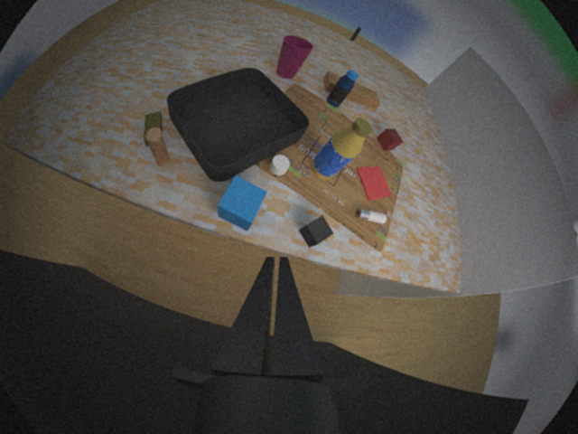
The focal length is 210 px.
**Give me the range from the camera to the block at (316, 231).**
The depth of the block at (316, 231) is 32.9 cm.

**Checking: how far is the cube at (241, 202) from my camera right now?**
The distance between the lens and the cube at (241, 202) is 28.4 cm.

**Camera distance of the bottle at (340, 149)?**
The camera sees the bottle at (340, 149) at a depth of 31.3 cm.

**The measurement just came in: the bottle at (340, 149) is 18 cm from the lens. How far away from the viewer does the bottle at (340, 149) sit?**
The distance between the lens and the bottle at (340, 149) is 18 cm.

